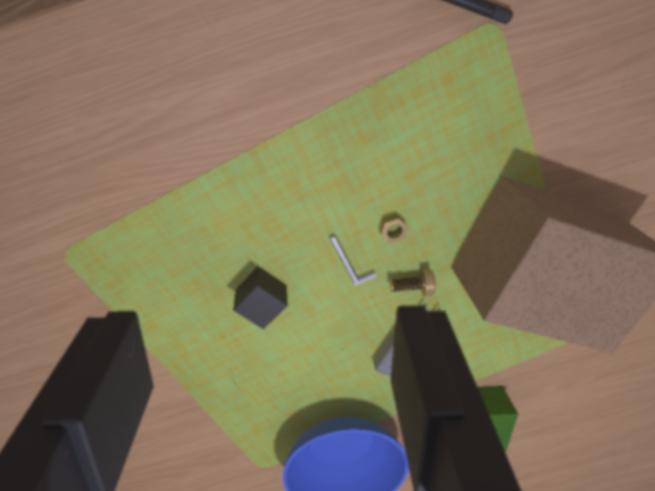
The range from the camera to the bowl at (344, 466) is 44 centimetres.
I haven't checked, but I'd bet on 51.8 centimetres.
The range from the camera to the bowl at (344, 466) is 44 centimetres.
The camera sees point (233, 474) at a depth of 44 centimetres.
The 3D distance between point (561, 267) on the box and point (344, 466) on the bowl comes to 26.9 centimetres.
